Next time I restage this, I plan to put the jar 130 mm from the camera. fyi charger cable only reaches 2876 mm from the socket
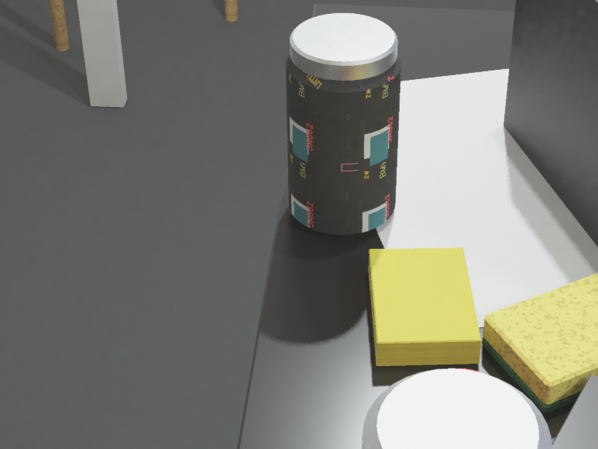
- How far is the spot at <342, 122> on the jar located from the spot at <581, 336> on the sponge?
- The direct distance between the spot at <342, 122> on the jar and the spot at <581, 336> on the sponge works out to 206 mm.
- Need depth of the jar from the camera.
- Relative to the camera, the jar sits at a depth of 763 mm.
